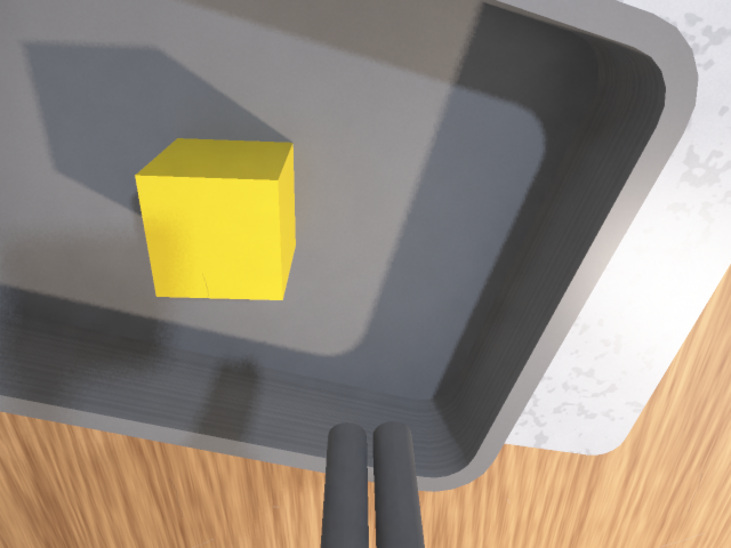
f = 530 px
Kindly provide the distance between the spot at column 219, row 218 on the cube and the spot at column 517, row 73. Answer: 10.7 cm
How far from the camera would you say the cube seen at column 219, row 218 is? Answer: 15.5 cm
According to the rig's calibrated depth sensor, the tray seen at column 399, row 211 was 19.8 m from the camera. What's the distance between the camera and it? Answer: About 19.8 cm, going by the photo. Is 19.8 m a typo?
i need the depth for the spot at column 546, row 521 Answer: 29.1 cm
